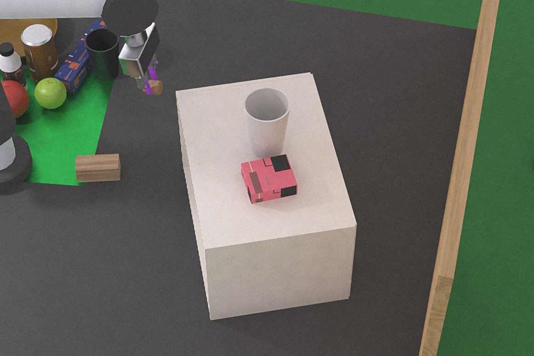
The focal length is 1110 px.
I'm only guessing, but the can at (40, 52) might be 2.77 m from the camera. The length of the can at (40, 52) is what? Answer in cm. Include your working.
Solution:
Depth ≈ 238.5 cm
Opposite edges: (34, 25), (46, 77)
Span in the image = √((46 − 34)² + (77 − 25)²) = 53 px
True span = depth × span in the image / focal length = 238.5 × 53 / 1110 = 11.4 cm
